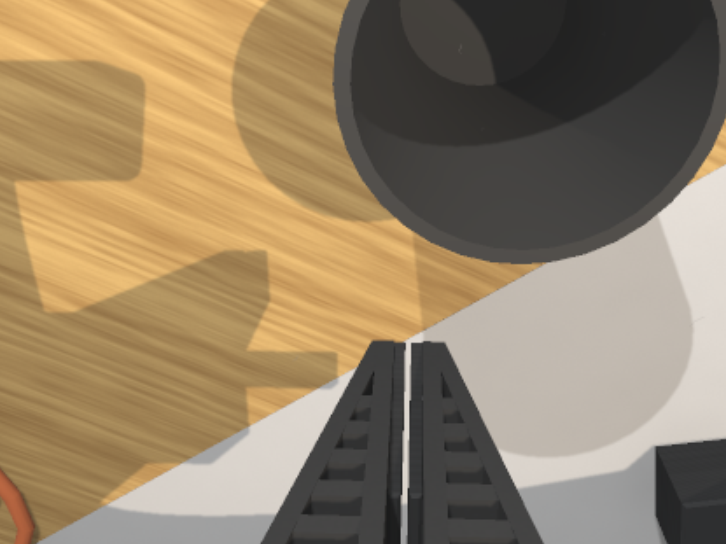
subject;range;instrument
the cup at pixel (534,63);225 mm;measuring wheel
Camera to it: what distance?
225 mm

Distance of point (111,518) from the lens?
Roughly 302 mm

